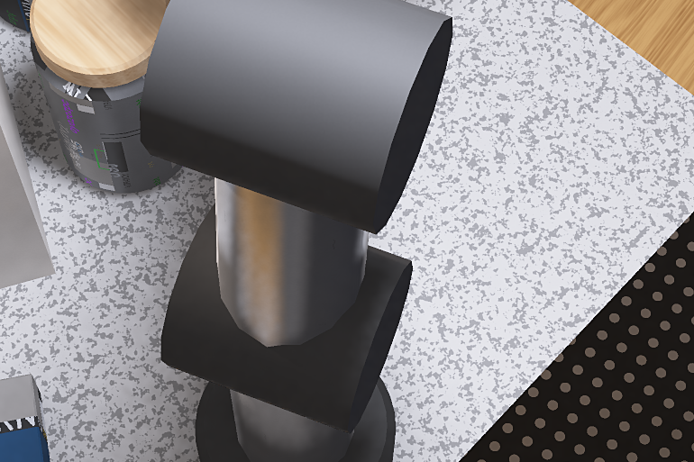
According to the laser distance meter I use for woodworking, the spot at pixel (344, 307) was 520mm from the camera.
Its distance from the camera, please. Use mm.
The z-distance from the camera to the spot at pixel (344, 307) is 520mm.
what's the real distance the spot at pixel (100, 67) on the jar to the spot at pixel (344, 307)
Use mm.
The segment joining the spot at pixel (100, 67) on the jar and the spot at pixel (344, 307) has a length of 177mm.
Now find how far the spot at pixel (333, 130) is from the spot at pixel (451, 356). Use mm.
Measured in 3D, the distance from the spot at pixel (451, 356) to the spot at pixel (333, 130) is 302mm.
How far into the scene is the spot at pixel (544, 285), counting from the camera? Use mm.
The z-distance from the camera to the spot at pixel (544, 285) is 719mm.
